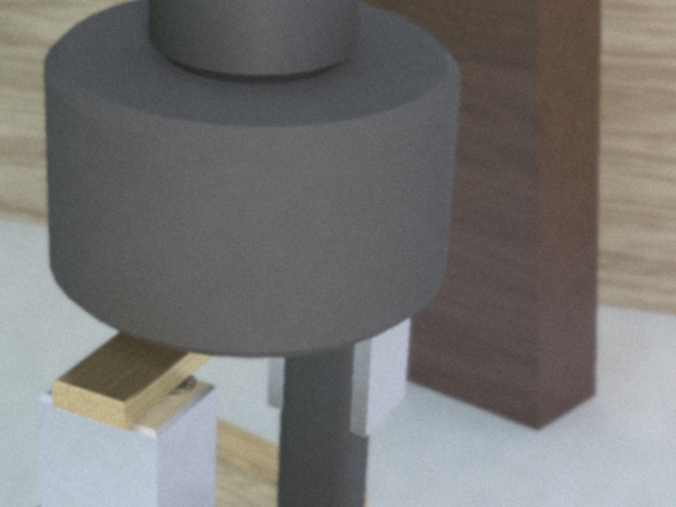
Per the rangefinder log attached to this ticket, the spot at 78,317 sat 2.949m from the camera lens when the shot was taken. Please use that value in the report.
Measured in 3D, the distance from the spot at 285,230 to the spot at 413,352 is 2.342m.
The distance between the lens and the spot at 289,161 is 0.322m.
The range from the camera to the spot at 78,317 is 2.949m.
